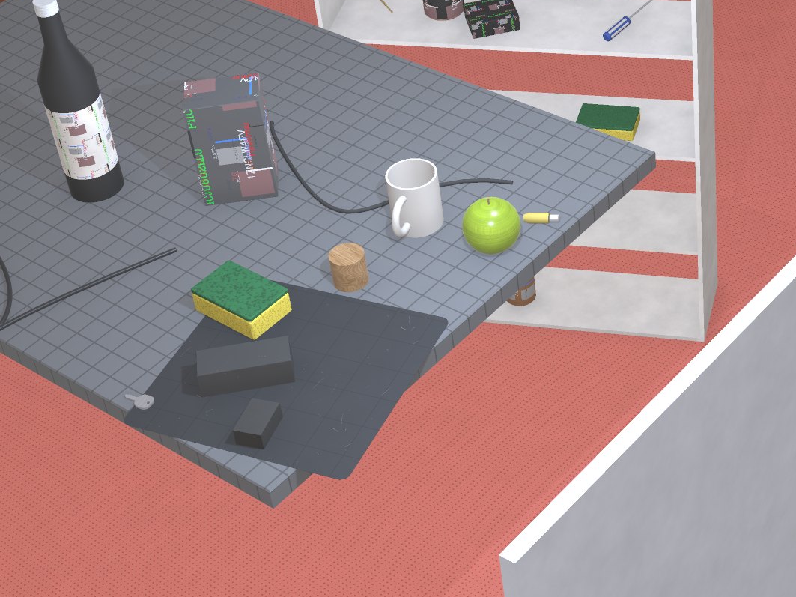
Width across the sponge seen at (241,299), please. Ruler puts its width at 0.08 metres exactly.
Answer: 0.08 metres
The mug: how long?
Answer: 0.11 metres
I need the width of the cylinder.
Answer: 0.05 metres
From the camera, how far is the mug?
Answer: 2.49 metres
